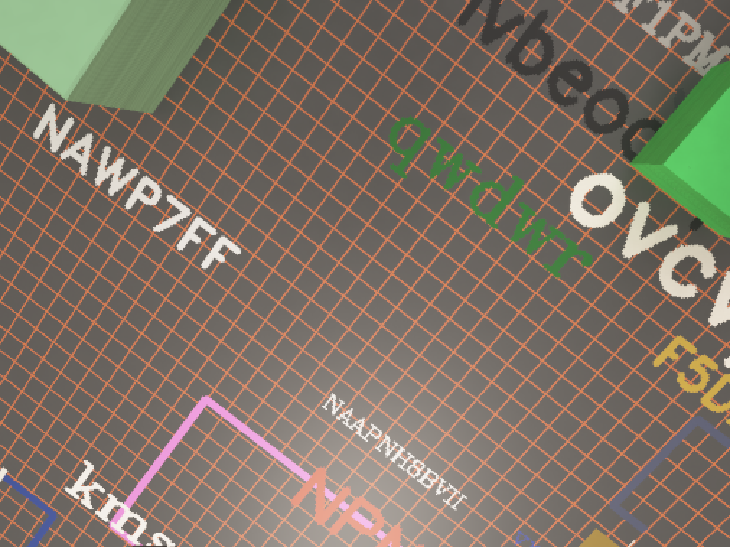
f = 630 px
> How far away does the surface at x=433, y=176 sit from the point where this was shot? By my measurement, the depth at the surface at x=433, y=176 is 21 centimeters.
21 centimeters.
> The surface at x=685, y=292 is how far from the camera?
20.2 centimeters.
